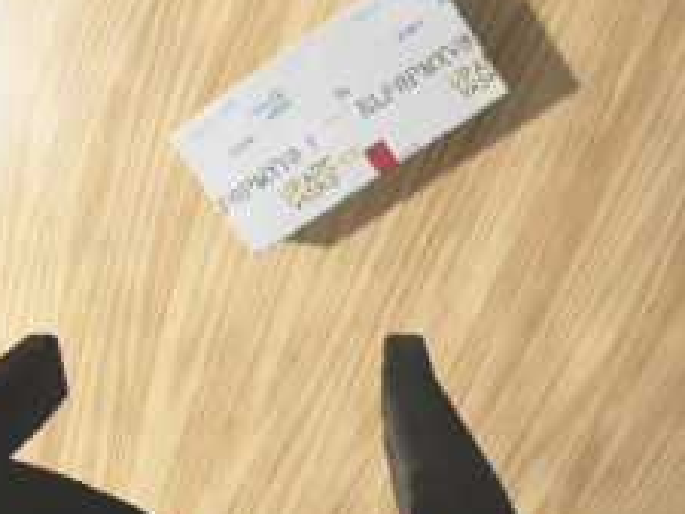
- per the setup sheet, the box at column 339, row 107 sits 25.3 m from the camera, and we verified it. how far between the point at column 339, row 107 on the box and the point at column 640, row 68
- About 11.4 cm.
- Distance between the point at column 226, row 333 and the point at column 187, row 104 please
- About 9.4 cm.
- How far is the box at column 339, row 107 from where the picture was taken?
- About 25.3 cm, going by the photo. Is 25.3 m a typo?
